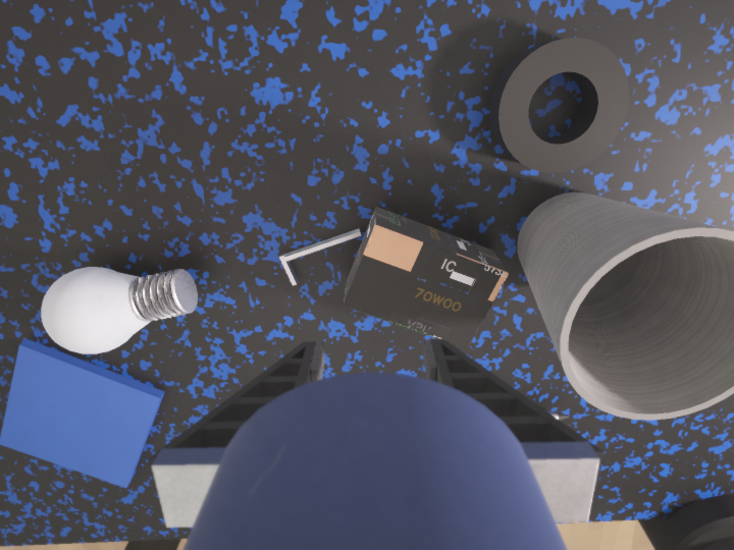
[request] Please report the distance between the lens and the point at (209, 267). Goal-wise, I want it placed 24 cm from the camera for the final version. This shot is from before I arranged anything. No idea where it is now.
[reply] 27.2 cm
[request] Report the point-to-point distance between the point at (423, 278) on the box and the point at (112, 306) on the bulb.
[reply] 16.3 cm
